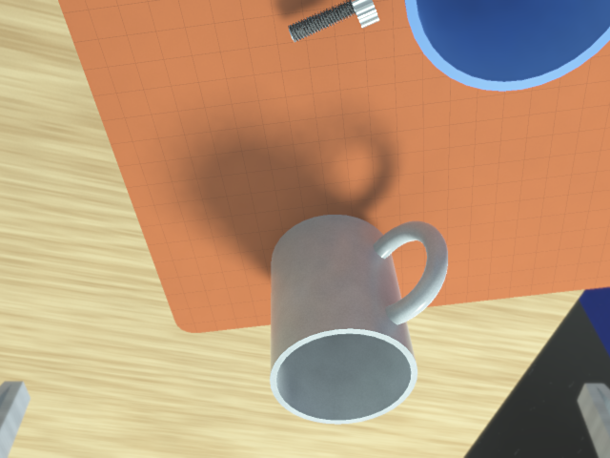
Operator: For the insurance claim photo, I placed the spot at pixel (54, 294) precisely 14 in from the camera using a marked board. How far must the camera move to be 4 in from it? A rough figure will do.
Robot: That would be 10 in.
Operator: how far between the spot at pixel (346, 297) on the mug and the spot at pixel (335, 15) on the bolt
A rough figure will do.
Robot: I get 5 in.
